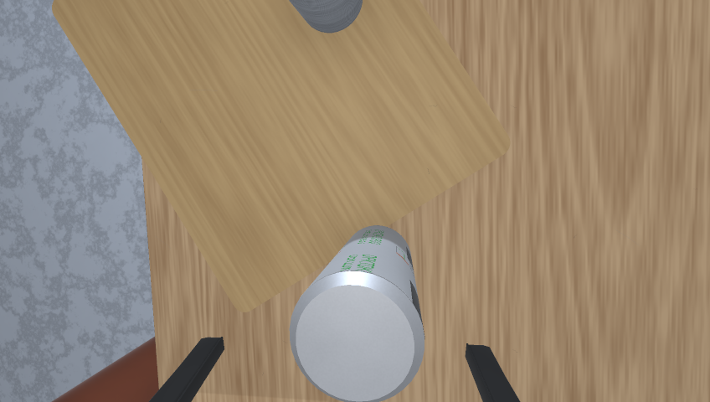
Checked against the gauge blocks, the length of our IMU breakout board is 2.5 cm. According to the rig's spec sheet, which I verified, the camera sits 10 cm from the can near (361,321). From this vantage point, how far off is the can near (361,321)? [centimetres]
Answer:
10 cm
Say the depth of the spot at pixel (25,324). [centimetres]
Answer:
Approx. 110 cm
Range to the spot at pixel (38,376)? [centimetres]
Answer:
Approx. 110 cm
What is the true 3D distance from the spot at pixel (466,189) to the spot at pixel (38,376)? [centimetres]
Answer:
Approx. 163 cm
